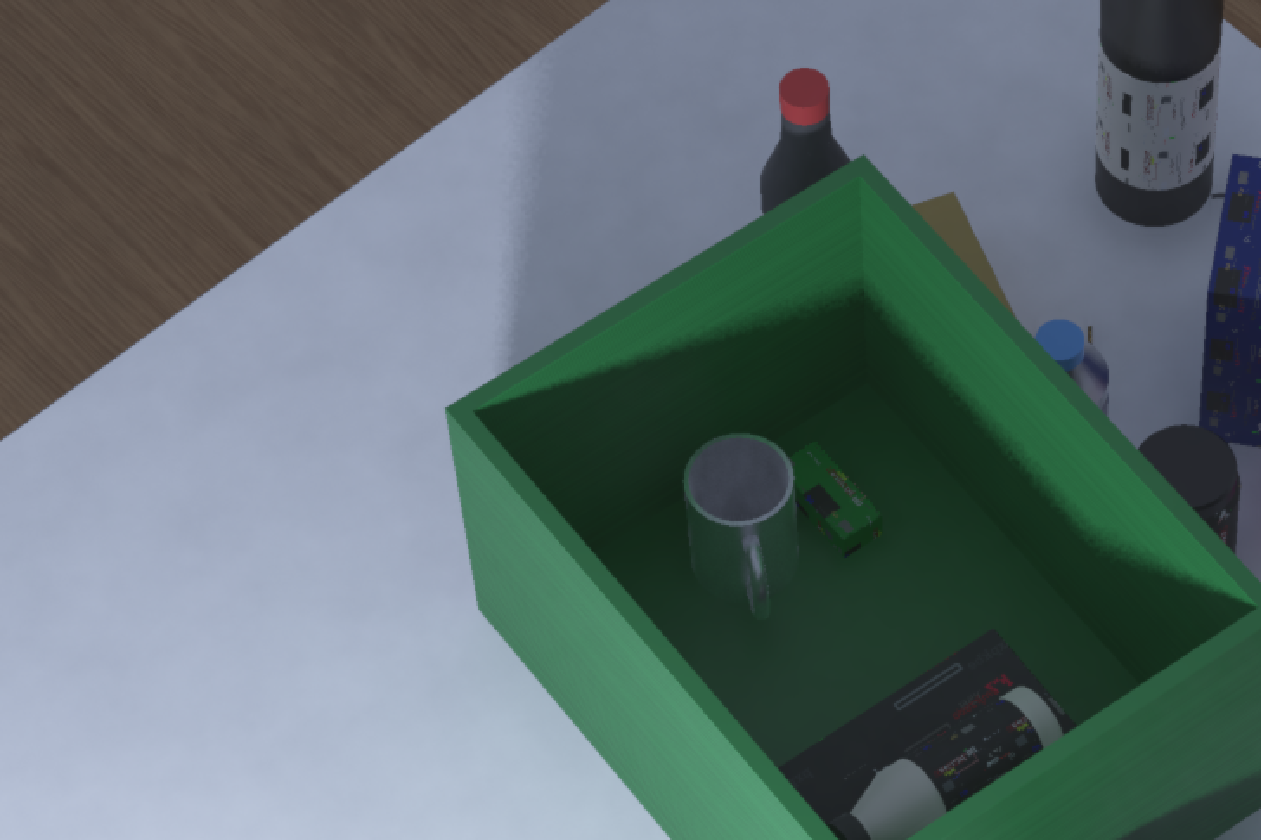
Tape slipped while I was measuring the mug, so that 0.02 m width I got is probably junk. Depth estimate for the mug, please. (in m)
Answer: 3.13 m.
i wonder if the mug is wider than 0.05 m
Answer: Yep.
